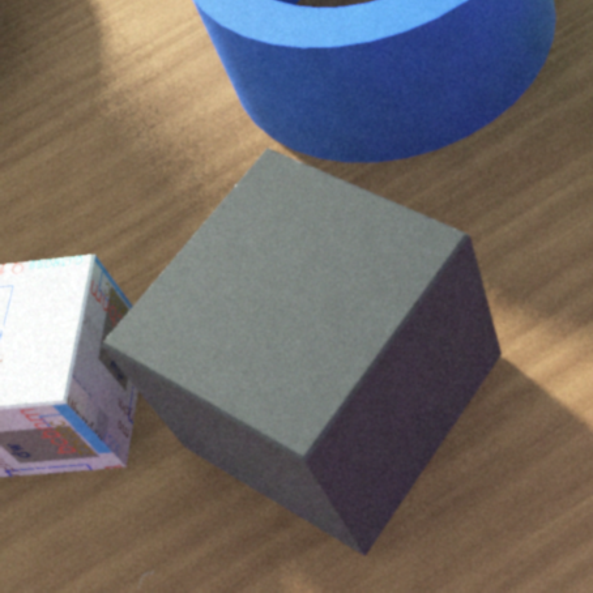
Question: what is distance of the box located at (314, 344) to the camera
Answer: 24.8cm

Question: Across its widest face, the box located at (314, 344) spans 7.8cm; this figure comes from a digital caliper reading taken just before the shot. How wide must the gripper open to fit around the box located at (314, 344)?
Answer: 7.8cm

